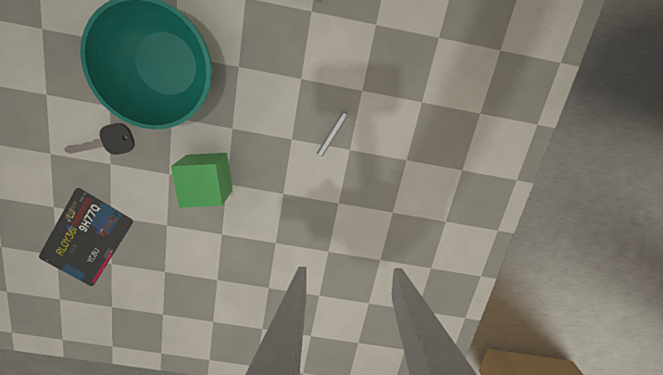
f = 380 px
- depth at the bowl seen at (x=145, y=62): 28.9 cm.
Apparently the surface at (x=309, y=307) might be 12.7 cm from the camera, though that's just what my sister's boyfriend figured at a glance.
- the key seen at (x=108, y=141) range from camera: 31 cm.
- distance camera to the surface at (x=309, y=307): 37.1 cm.
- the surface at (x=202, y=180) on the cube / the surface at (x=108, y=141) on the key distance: 9.1 cm.
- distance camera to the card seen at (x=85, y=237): 34.2 cm.
